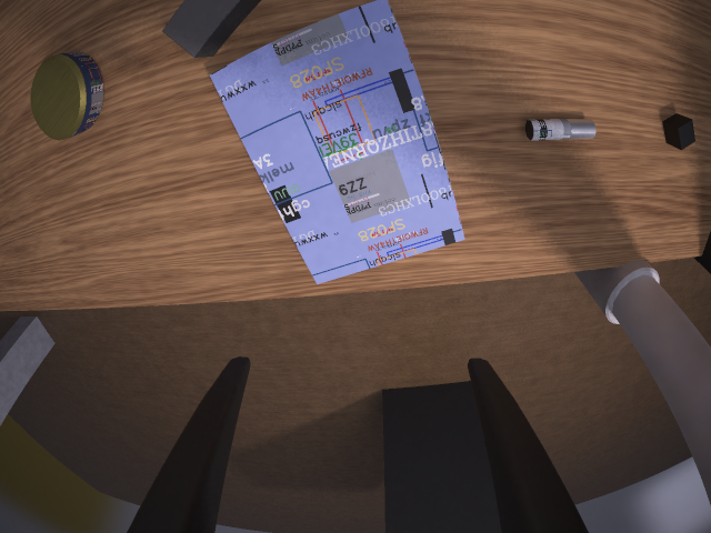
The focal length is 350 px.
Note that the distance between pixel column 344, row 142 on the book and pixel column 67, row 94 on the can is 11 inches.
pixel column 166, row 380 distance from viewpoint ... 66 inches
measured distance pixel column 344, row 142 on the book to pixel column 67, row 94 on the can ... 11 inches
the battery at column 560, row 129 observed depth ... 10 inches
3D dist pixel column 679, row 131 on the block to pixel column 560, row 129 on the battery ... 6 inches
